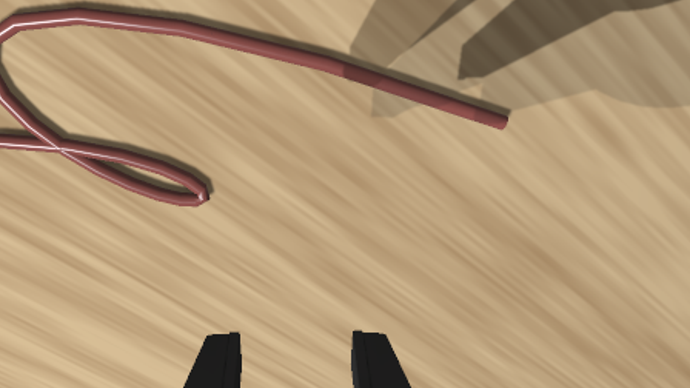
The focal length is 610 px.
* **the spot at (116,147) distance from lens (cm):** 21.2
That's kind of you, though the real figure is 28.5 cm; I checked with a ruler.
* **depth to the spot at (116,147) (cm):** 28.5
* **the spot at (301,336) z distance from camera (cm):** 36
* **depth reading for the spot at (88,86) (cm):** 26.9
